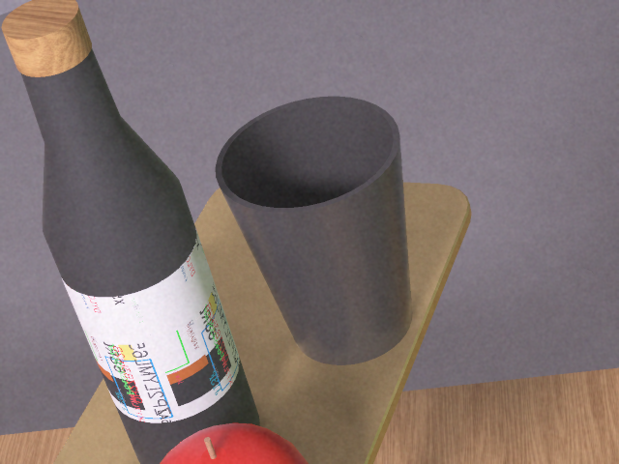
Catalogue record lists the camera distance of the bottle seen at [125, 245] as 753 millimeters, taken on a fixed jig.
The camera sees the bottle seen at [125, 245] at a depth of 753 millimeters.
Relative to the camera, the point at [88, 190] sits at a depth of 743 millimeters.
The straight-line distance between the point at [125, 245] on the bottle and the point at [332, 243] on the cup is 127 millimeters.
